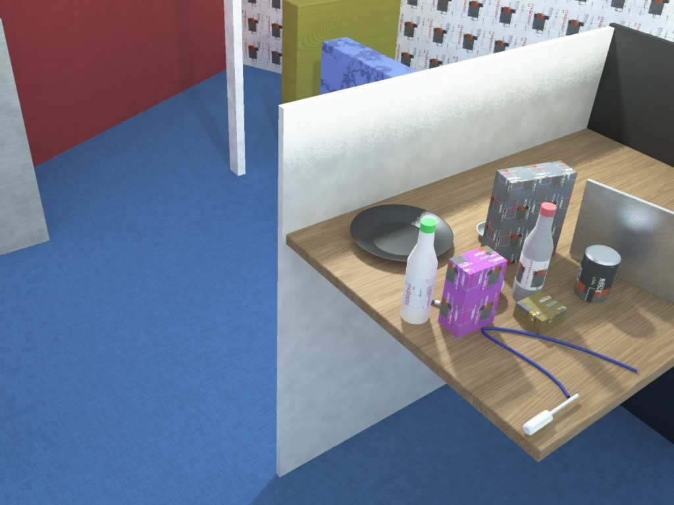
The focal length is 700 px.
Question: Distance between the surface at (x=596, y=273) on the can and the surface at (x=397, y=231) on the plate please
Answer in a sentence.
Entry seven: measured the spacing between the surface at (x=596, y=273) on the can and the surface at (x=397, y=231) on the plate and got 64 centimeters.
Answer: From the surface at (x=596, y=273) on the can to the surface at (x=397, y=231) on the plate it is 64 centimeters.

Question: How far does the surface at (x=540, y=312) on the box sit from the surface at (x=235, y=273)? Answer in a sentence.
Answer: Measured point to point, the surface at (x=540, y=312) on the box and the surface at (x=235, y=273) are 247 centimeters apart.

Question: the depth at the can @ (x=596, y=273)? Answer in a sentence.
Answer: The can @ (x=596, y=273) has a depth from the camera of 201 centimeters.

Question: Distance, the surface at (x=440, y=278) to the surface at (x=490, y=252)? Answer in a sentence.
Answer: The vector from the surface at (x=440, y=278) to the surface at (x=490, y=252) has a length of 28 centimeters.

